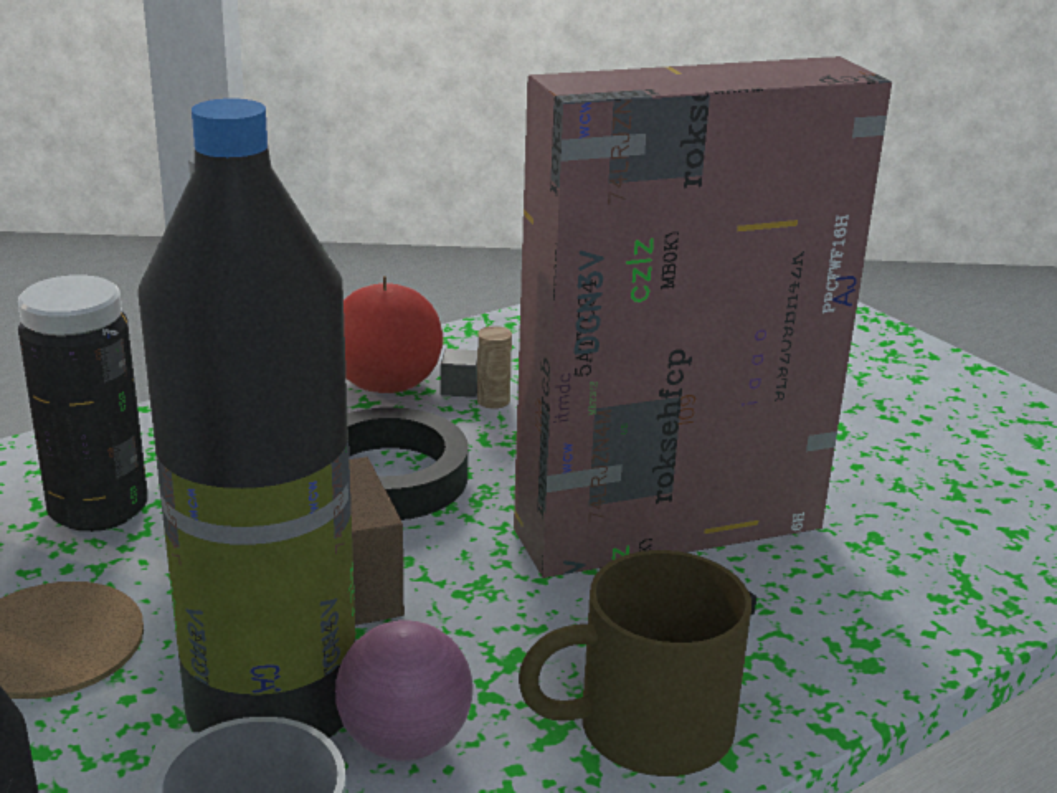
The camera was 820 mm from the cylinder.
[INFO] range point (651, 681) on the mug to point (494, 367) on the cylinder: 318 mm
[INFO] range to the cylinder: 820 mm
